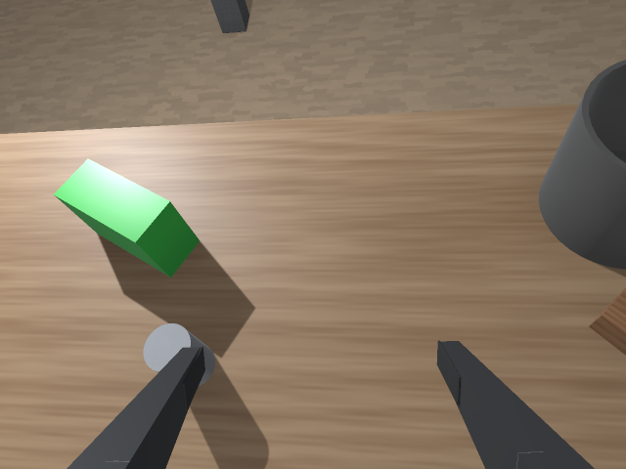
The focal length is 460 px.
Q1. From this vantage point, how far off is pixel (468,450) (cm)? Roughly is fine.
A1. Looks like 23 centimeters.

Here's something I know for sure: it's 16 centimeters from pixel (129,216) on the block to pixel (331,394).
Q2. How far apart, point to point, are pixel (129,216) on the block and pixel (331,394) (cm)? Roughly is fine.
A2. It comes to 16 centimeters.

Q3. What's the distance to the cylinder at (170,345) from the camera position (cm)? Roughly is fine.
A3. The depth is 25 centimeters.

